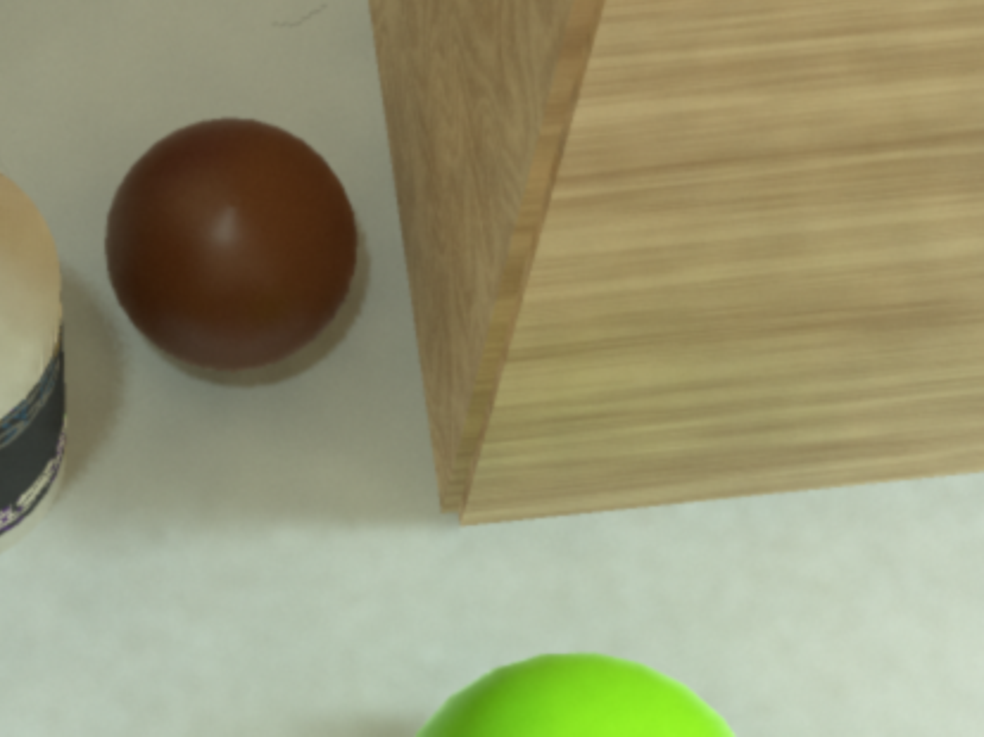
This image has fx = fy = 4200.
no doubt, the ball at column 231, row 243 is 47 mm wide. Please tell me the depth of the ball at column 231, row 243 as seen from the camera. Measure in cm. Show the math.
Real span = 4.7 cm (your figure)
Edges: (143, 156), (319, 332)
Apparent span = sqrt((319 - 143)**2 + (332 - 156)**2) = 249 px
Distance from the camera = focal length * real span / apparent span = 4200 * 4.7 / 249 = 79.3 cm
